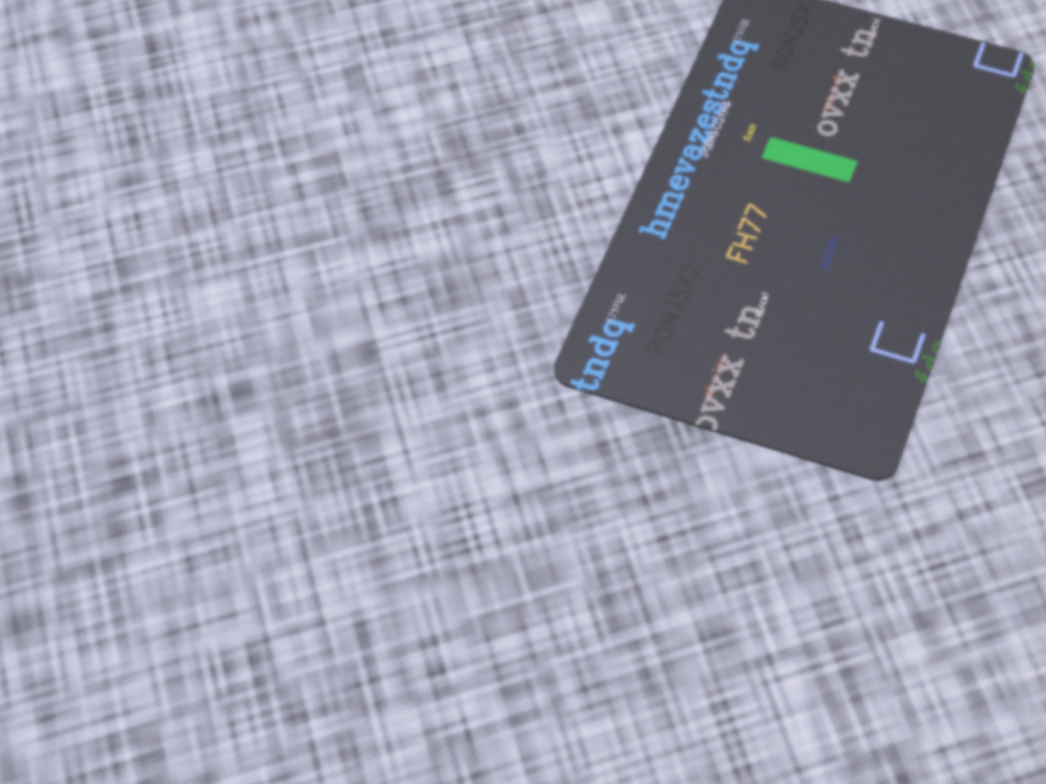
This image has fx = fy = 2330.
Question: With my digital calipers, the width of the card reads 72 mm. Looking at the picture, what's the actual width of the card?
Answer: 72 mm.

